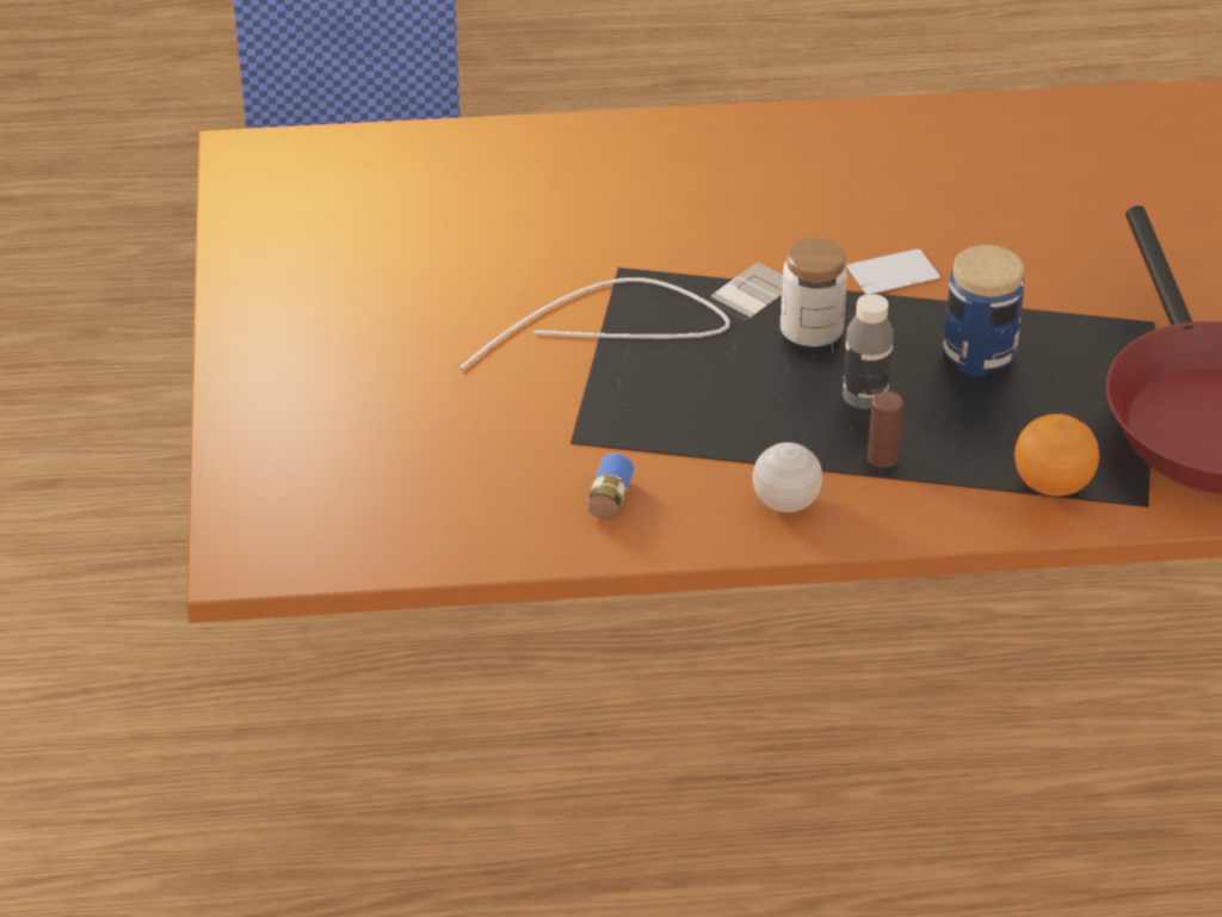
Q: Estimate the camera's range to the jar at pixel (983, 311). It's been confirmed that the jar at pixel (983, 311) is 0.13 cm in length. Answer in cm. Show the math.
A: 0.13 cm can't be right, so I'll go by the picture.
Real size ≈ 13.1 cm
Edges: (976, 375), (991, 247)
Apparent size = √((991 - 976)² + (375 - 247)²) = 129 px
Focal length ≈ 2830 px
Depth = focal length · real size / apparent size = 2830 · 13.1 / 129 = 287.4 cm
